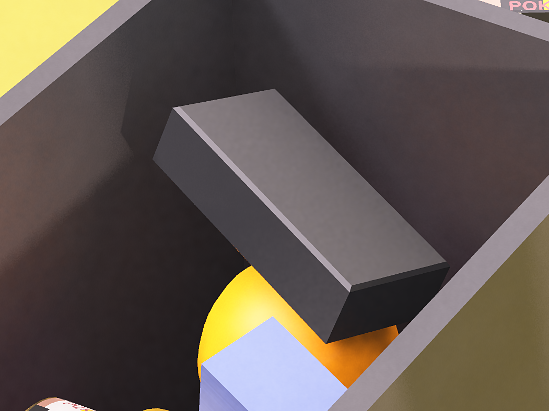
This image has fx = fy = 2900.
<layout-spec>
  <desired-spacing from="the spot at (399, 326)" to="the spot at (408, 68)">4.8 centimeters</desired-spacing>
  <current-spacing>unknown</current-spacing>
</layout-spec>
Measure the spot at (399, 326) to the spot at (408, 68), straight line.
approx. 13 centimeters

